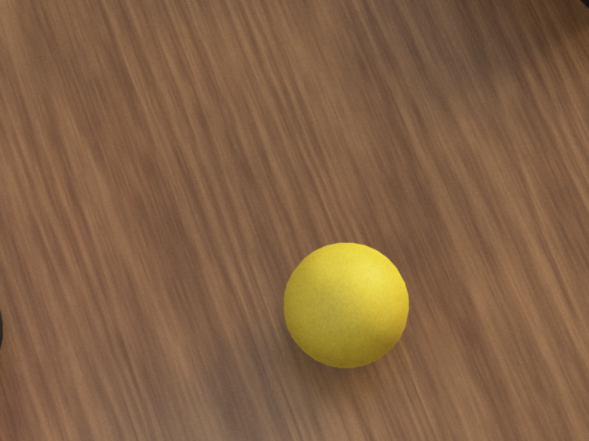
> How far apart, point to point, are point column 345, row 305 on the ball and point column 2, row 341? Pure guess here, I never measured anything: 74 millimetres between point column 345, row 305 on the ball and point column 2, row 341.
118 millimetres.
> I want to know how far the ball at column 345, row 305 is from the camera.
538 millimetres.
